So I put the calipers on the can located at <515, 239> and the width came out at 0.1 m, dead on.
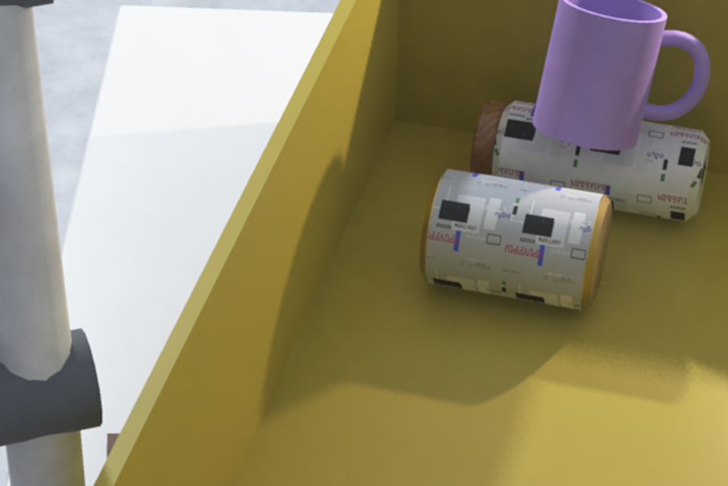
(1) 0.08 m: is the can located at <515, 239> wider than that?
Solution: yep
